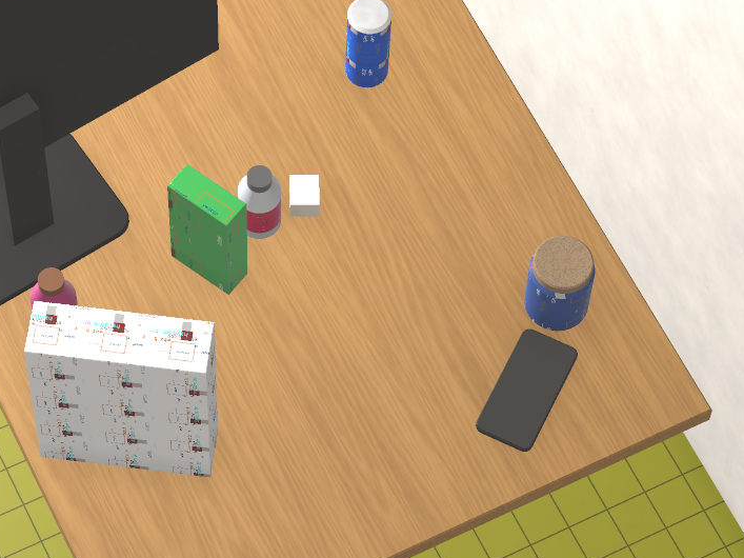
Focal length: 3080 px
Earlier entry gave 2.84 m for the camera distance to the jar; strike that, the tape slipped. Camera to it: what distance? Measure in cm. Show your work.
Real span ≈ 7.5 cm
Opposite edges: (527, 277), (592, 288)
Span in pixels = √((592 − 527)² + (288 − 277)²) = 66 px
Depth = focal length × real span ÷ span in pixels = 3080 × 7.5 ÷ 66 = 350.0 cm
